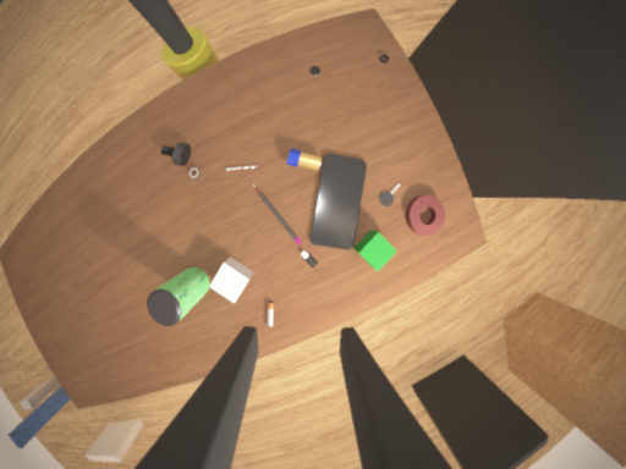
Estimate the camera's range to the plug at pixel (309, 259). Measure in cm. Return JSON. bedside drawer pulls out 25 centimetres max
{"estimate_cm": 43.1}
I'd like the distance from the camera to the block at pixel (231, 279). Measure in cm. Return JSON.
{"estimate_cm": 39.1}
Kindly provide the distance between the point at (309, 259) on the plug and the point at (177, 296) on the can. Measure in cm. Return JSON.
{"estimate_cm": 21.1}
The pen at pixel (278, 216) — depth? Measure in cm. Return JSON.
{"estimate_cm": 42.4}
